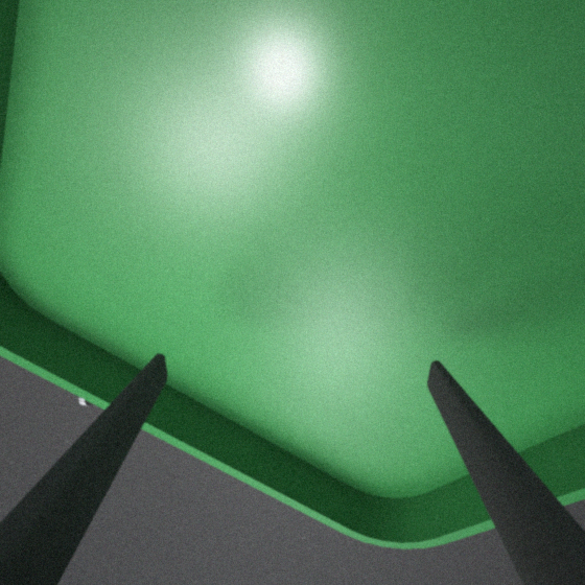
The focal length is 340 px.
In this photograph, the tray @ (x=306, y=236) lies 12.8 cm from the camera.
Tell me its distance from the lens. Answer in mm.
128 millimeters

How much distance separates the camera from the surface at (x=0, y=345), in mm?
156 millimeters

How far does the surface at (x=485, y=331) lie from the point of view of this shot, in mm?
137 millimeters

